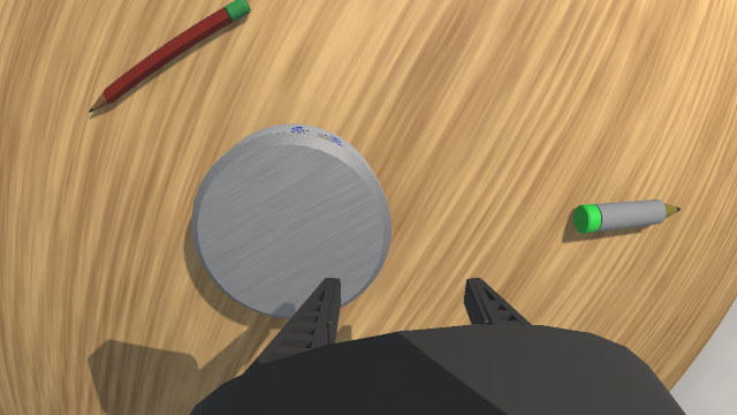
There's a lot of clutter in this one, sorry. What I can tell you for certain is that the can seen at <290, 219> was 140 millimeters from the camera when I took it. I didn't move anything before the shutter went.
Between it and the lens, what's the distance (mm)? 140 millimeters
